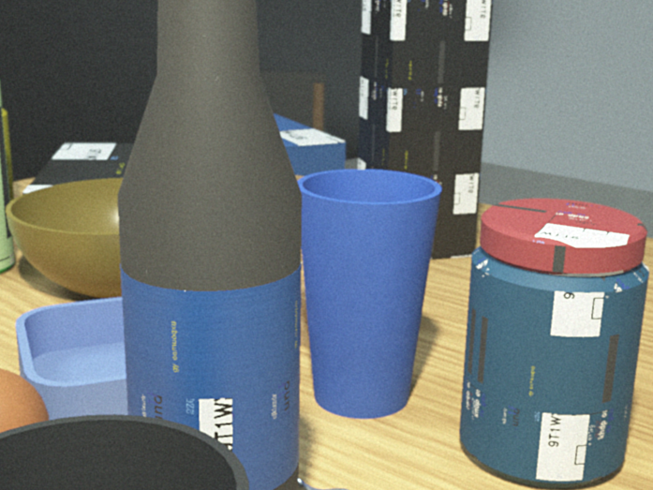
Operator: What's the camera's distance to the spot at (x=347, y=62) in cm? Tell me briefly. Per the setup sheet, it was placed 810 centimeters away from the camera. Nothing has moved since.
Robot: The camera is 810cm from the spot at (x=347, y=62).
